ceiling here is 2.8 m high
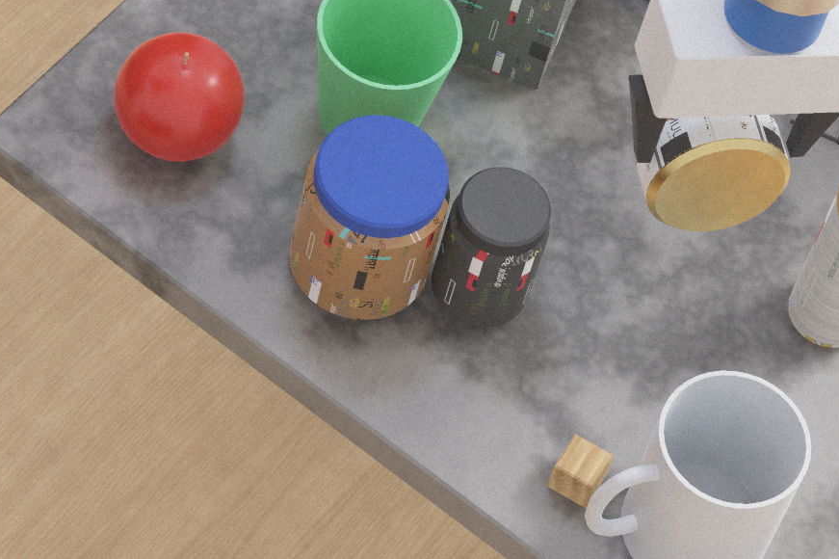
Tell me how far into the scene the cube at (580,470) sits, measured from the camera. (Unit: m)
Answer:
about 2.2 m
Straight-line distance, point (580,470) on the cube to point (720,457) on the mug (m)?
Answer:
about 0.1 m
